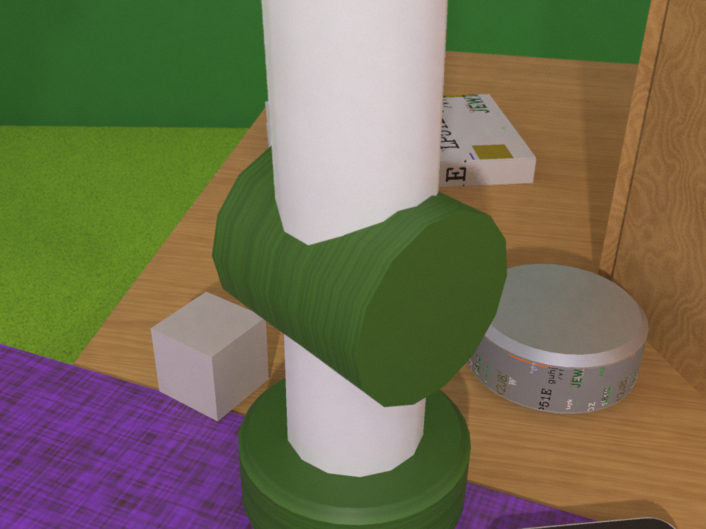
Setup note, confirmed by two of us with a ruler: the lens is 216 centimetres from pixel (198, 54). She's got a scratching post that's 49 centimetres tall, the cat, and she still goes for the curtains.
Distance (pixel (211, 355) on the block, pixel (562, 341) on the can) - 13 centimetres
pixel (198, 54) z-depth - 216 centimetres
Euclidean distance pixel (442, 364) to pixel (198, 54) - 205 centimetres
